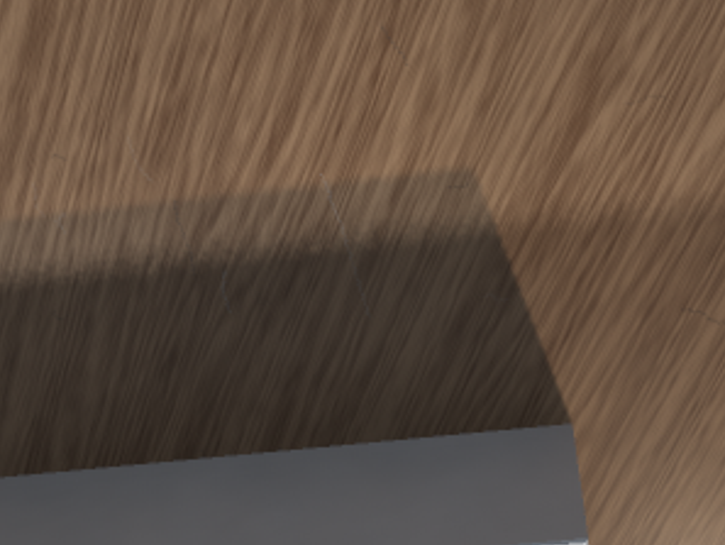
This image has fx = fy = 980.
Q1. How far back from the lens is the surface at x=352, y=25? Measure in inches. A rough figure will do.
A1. 11in

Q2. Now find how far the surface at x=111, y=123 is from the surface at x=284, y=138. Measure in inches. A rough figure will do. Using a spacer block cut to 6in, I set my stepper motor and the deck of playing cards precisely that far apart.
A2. 2in

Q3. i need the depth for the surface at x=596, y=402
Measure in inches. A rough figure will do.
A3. 12in

